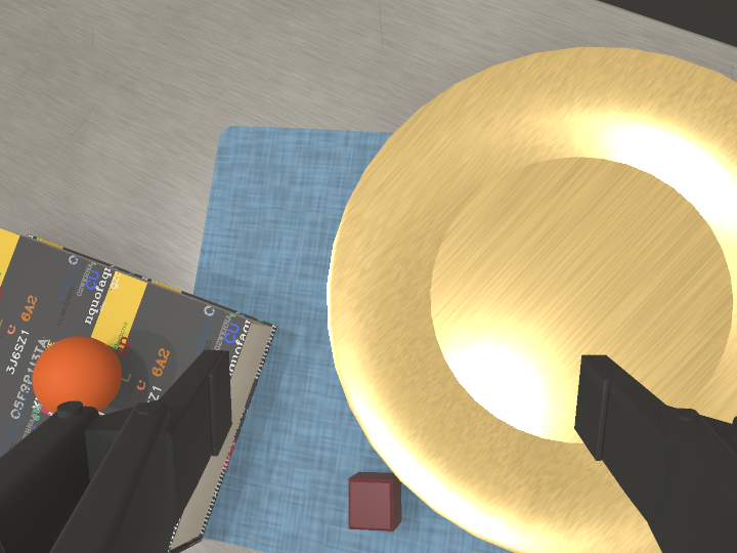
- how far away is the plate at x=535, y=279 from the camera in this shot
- I'd say 12.2 in.
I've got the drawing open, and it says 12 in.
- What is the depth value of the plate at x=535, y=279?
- According to the information above, 12 in.
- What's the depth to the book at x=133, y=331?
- The camera is 12.6 in from the book at x=133, y=331.
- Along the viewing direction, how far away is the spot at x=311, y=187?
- It's 13.6 in away.
